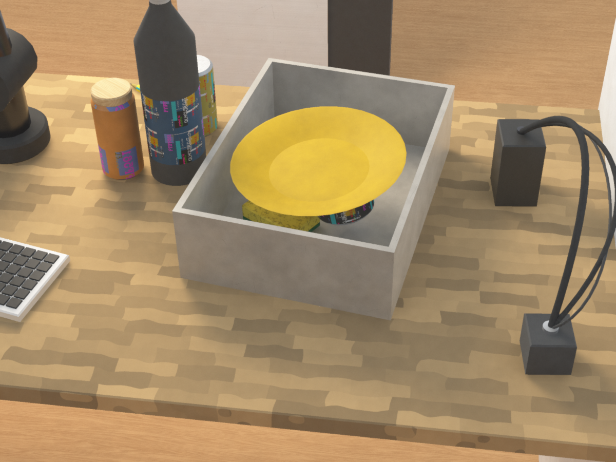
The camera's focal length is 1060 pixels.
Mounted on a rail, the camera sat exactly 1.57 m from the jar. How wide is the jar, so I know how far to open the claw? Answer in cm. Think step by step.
Depth: about 157.0 cm (as stated)
Opposite edges: (95, 131), (138, 125)
Apparent size = sqrt((138 - 95)^2 + (131 - 125)^2) = 43 px
Physical size = depth * apparent size / focal length = 157.0 * 43 / 1060 = 6.4 cm
